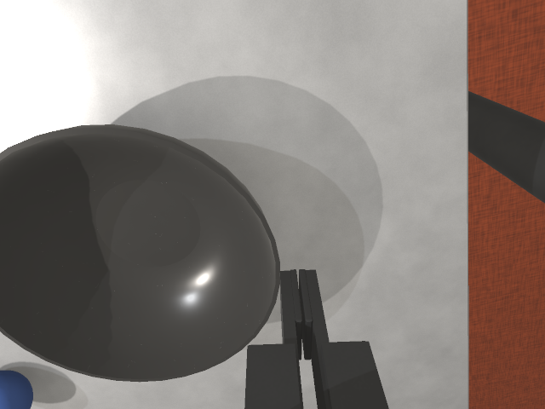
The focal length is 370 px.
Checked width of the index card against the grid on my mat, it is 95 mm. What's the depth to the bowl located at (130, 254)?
About 306 mm

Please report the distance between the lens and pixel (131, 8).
About 226 mm

